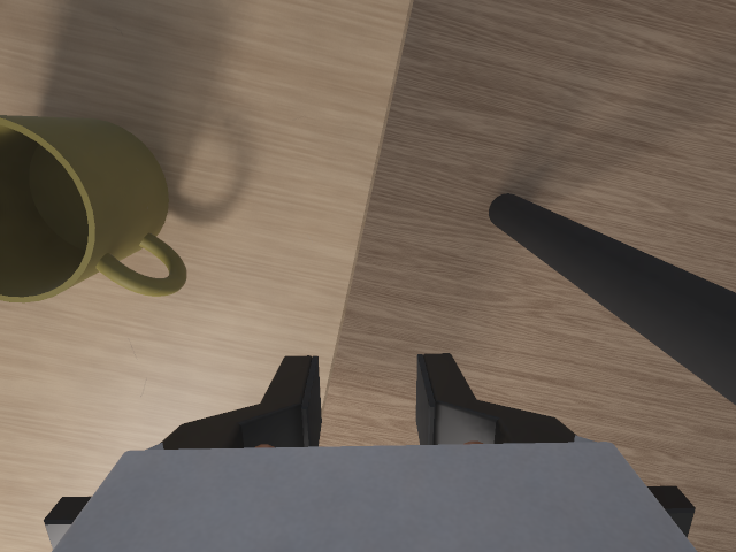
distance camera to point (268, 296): 30.8cm
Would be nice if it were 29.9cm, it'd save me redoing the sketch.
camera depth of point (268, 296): 30.8cm
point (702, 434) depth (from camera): 135.9cm
